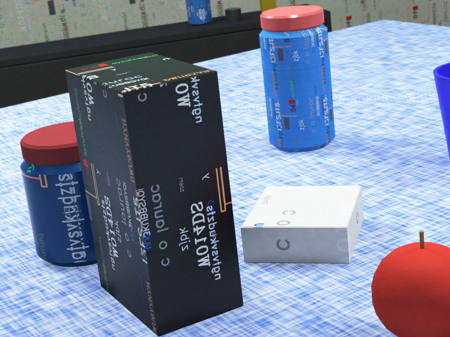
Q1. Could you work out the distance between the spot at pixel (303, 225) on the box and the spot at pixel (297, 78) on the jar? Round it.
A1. 10 inches.

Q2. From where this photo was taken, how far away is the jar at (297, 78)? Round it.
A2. 34 inches.

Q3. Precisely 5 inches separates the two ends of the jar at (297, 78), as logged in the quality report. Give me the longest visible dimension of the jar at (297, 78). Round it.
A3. 5 inches.

